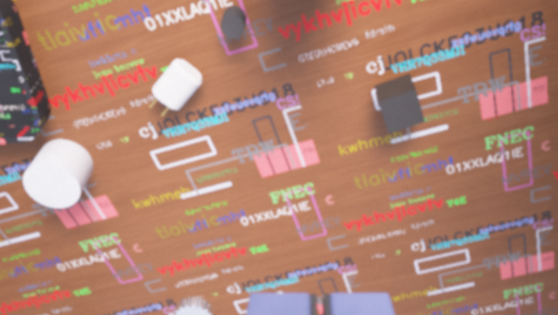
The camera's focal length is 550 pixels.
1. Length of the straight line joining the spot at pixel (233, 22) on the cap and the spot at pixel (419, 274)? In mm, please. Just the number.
368
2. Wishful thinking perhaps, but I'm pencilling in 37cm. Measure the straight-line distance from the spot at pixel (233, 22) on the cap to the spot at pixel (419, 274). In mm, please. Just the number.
368
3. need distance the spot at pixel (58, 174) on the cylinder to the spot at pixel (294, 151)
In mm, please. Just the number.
224
